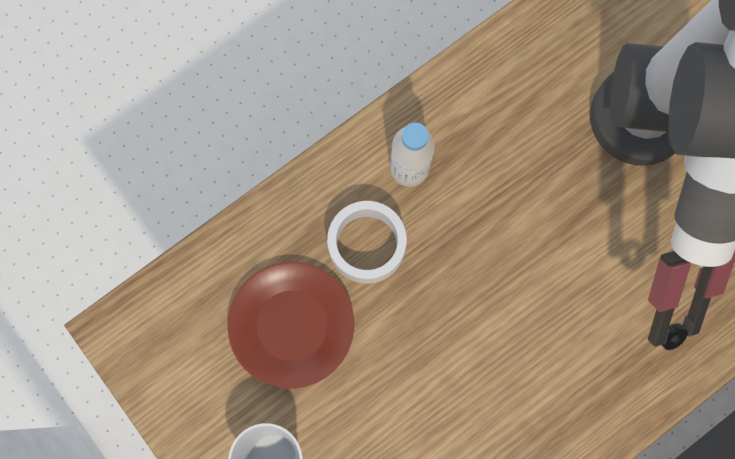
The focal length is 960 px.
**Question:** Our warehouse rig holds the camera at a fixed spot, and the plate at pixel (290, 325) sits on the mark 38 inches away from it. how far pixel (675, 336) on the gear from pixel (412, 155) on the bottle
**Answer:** 11.2 inches.

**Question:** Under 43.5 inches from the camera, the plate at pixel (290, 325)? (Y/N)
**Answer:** Y.

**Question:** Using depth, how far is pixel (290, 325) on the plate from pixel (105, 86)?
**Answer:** 34.8 inches.

